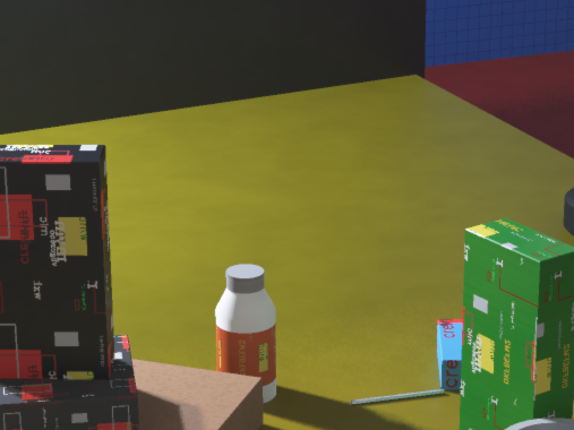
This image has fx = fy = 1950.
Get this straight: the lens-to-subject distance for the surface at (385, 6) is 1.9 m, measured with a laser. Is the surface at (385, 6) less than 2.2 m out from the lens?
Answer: yes
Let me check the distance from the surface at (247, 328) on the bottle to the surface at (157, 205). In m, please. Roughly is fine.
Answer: 0.4
